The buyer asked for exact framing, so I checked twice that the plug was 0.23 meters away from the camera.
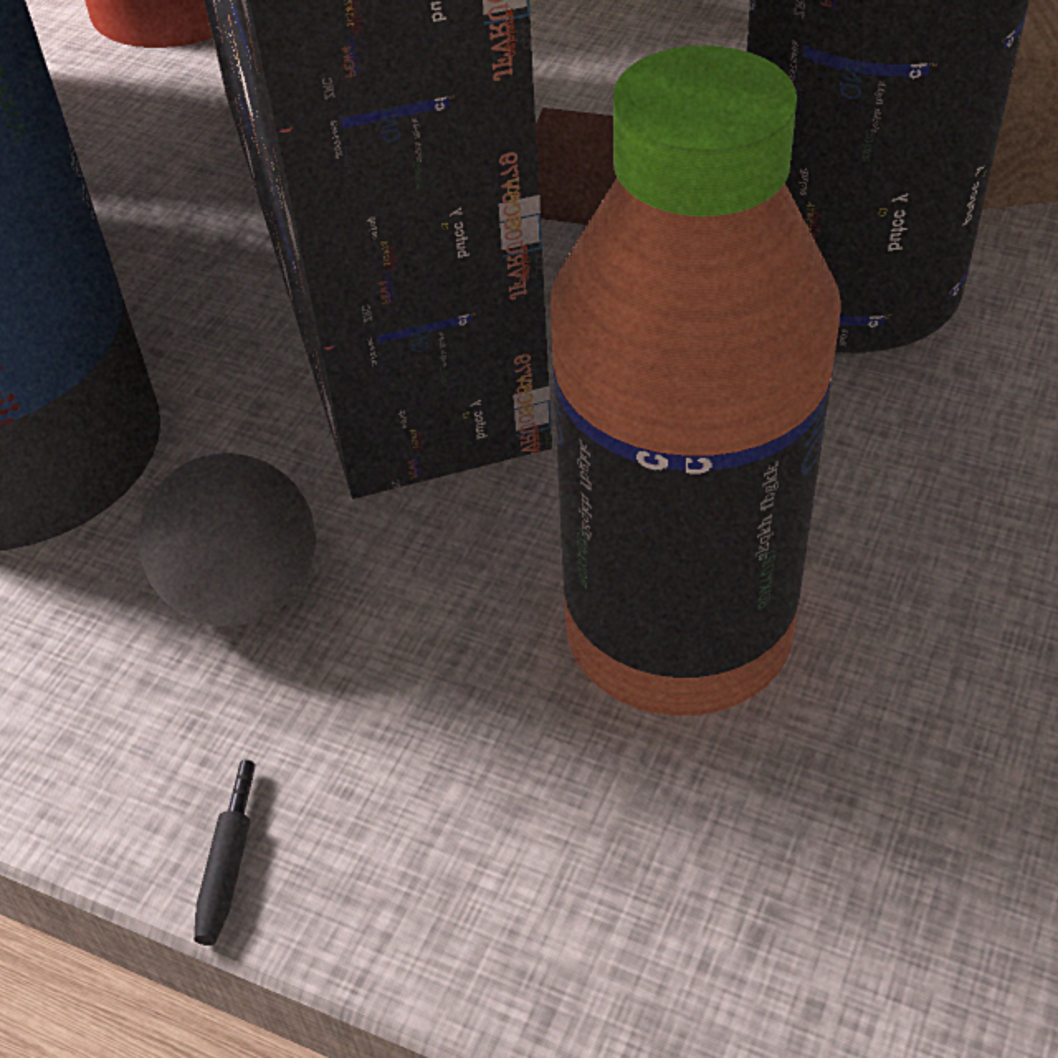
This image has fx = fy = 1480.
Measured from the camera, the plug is 0.23 meters away.
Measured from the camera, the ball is 0.245 meters away.
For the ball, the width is 0.029 meters.
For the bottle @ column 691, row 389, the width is 0.039 meters.
